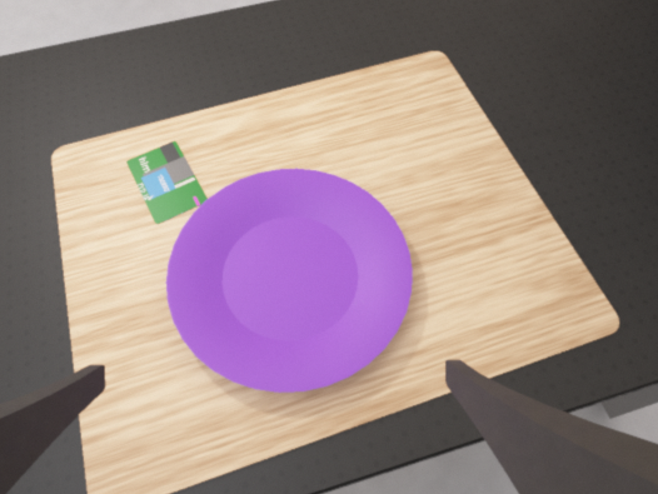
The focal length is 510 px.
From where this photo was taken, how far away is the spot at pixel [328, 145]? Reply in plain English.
That's 51.5cm.

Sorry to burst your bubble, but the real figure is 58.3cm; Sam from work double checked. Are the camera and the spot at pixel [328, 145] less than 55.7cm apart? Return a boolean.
False

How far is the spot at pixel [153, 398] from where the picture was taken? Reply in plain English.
It's 44.8cm away.

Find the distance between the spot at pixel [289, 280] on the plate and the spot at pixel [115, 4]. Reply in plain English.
Straight line: 198.6cm.

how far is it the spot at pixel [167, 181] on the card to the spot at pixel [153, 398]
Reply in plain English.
It comes to 23.5cm.

